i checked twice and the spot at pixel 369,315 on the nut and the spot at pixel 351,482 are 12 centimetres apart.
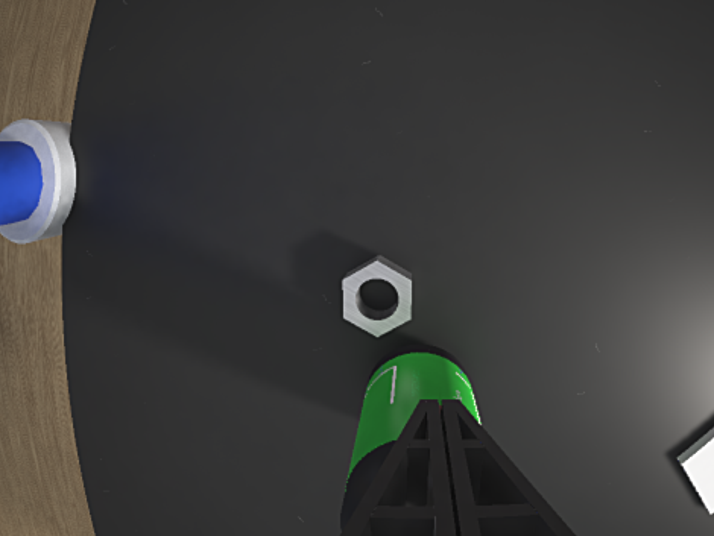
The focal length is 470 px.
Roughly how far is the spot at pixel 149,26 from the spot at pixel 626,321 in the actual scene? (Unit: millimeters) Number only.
388
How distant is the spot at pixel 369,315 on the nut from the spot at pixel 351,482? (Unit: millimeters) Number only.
120
